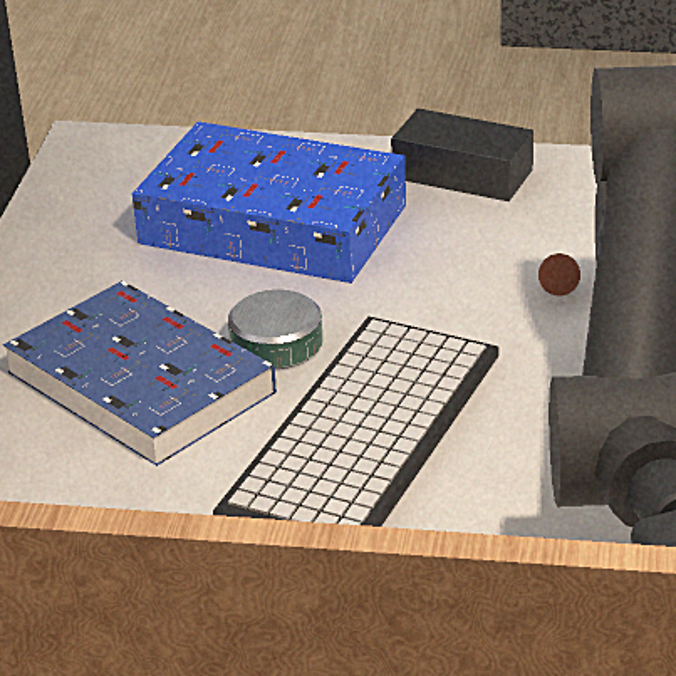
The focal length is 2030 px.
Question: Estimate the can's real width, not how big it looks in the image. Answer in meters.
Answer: 0.08

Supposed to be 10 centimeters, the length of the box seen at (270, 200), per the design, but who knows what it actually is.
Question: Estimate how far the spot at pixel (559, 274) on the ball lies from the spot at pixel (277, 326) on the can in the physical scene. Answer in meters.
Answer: 0.27

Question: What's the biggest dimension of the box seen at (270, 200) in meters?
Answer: 0.25

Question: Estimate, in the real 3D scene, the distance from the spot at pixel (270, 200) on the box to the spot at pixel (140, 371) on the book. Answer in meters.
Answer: 0.26

